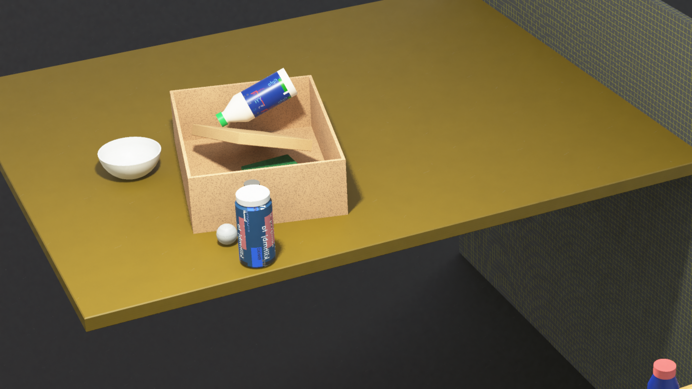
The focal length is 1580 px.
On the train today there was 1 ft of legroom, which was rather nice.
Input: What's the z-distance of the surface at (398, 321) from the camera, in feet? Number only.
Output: 13.7
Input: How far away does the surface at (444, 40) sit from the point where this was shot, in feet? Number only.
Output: 12.4
